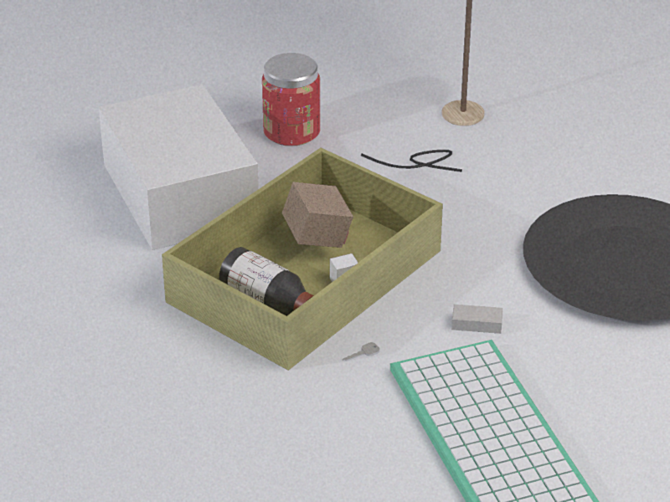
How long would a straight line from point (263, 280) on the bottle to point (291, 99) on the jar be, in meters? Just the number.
0.37
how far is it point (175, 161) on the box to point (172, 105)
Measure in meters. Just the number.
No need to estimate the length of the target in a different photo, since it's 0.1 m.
0.13
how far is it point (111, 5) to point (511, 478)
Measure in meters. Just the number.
1.2
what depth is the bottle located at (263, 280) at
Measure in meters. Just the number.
2.03
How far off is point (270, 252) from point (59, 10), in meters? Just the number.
0.72
